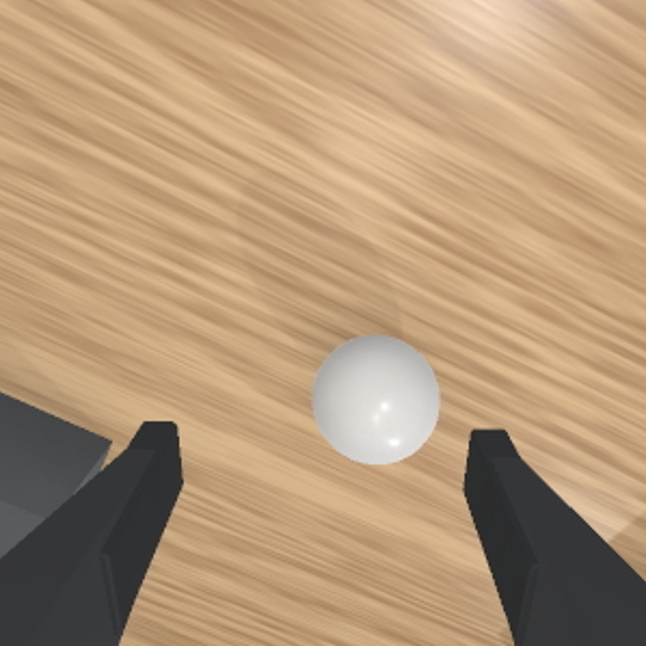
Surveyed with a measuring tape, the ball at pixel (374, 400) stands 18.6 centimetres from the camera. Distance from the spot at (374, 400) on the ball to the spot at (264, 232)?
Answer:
8.6 centimetres
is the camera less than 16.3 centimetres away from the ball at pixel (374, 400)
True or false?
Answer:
false
